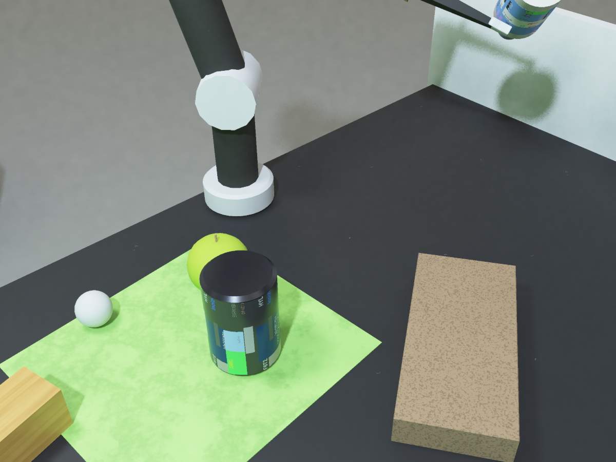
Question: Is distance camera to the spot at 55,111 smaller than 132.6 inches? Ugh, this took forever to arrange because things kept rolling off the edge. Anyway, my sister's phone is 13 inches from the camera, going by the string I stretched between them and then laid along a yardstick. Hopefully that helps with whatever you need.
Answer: Yes.

